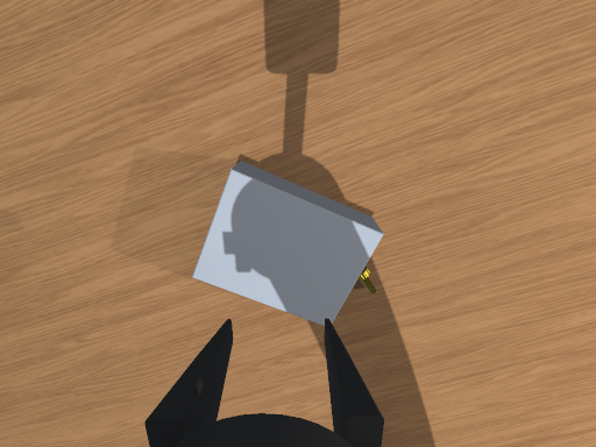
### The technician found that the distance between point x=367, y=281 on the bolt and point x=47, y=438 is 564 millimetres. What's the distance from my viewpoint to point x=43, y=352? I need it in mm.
417 millimetres

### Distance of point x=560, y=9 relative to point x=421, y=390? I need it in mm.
471 millimetres

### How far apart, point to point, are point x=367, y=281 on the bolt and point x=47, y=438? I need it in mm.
564 millimetres

